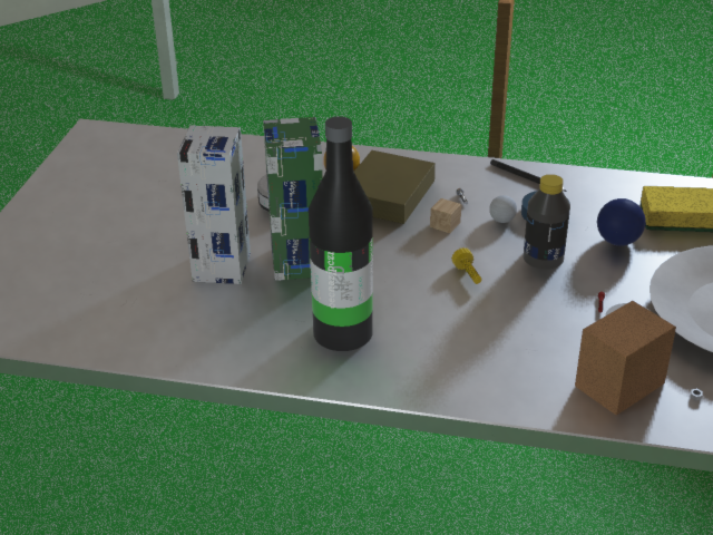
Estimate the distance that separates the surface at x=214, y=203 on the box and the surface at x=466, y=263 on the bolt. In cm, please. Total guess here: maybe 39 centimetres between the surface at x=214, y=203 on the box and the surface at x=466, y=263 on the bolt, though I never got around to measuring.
A string stretched from the surface at x=214, y=203 on the box to the surface at x=466, y=263 on the bolt would measure 35 centimetres.
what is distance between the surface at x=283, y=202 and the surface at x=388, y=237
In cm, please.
Measured in 3D, the distance from the surface at x=283, y=202 to the surface at x=388, y=237 is 21 centimetres.
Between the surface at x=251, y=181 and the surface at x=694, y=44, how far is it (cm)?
The vector from the surface at x=694, y=44 to the surface at x=251, y=181 has a length of 276 centimetres.
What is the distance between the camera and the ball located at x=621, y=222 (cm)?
The ball located at x=621, y=222 sits 152 centimetres from the camera.
